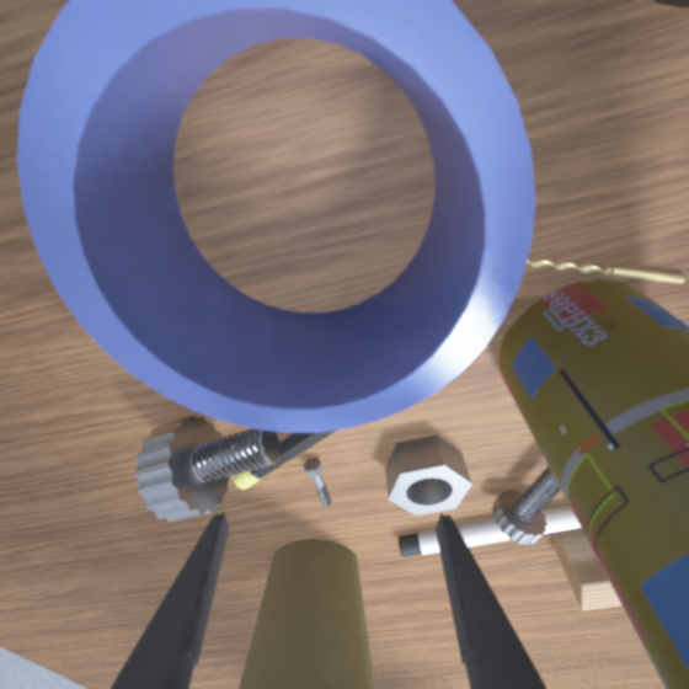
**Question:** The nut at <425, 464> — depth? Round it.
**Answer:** It's roughly 16cm from the lens.

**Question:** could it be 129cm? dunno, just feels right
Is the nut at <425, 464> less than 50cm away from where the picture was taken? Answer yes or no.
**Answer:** yes

